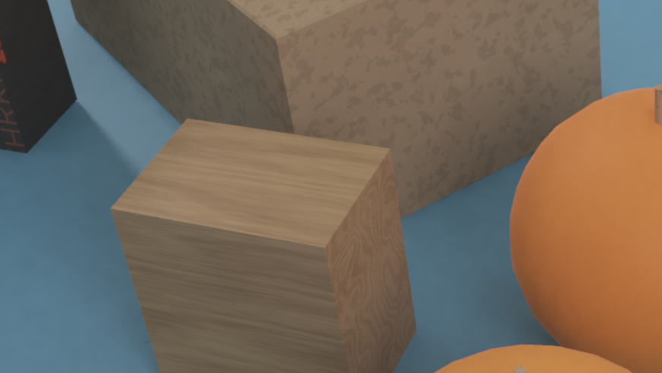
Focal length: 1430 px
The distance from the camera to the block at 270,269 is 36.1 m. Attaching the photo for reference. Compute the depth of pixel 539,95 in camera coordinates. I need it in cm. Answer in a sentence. It's 46.4 centimeters away.
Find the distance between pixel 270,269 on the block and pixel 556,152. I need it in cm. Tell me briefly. Looks like 7.9 centimeters.
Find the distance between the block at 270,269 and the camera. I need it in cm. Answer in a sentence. It looks closer to 36.1 centimeters, so I'd double-check that 36.1 m.
